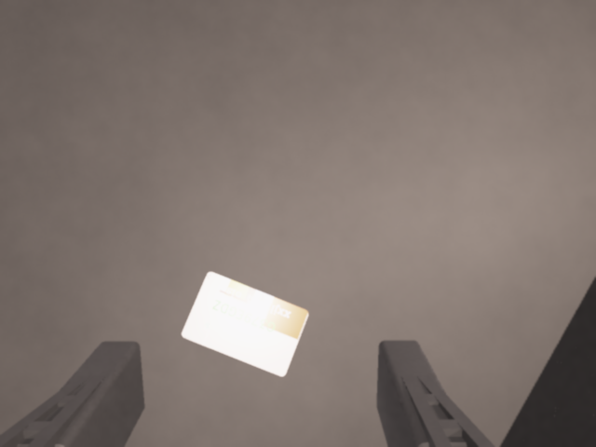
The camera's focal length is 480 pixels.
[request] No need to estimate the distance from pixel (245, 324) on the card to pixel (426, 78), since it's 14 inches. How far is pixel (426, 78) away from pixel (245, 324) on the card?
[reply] 14 inches
